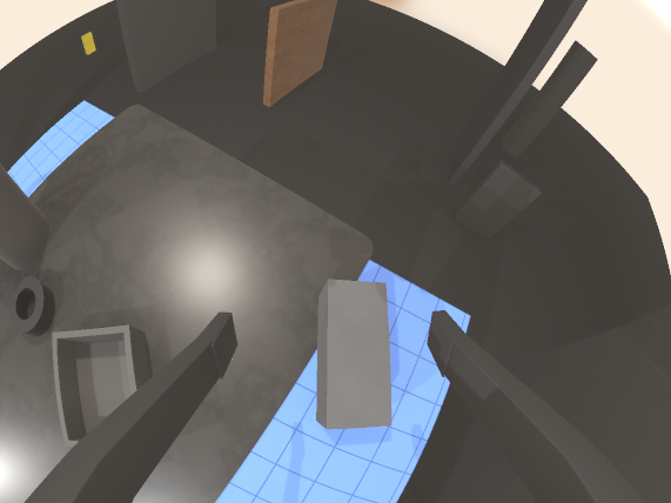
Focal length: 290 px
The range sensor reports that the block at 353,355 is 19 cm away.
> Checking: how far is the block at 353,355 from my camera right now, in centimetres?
19cm
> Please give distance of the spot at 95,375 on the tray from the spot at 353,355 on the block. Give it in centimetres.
21.6cm
